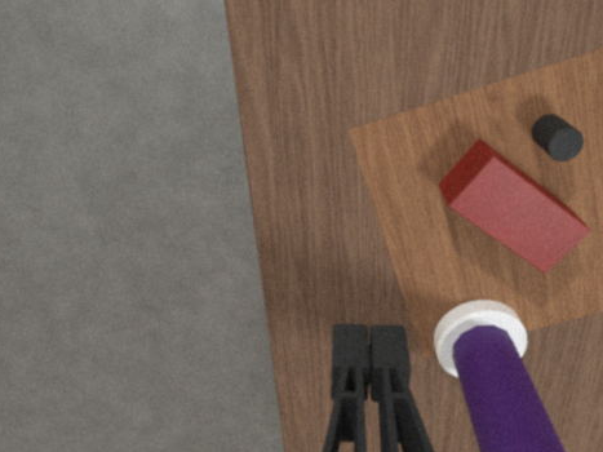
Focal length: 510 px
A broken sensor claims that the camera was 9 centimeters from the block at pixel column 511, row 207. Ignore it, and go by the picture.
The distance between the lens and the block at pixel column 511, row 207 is 39 centimeters.
